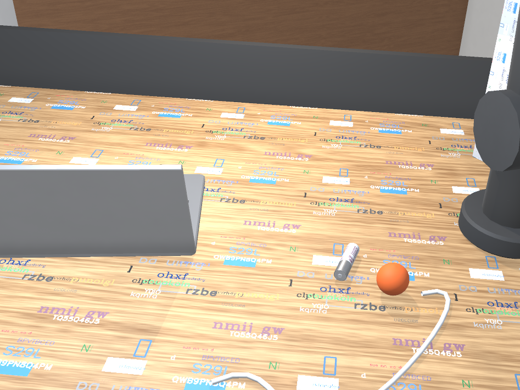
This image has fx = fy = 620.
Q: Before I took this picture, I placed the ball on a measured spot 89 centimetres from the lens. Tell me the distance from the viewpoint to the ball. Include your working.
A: Depth = 89.0 cm (given)
So the depth is 89.0 cm.
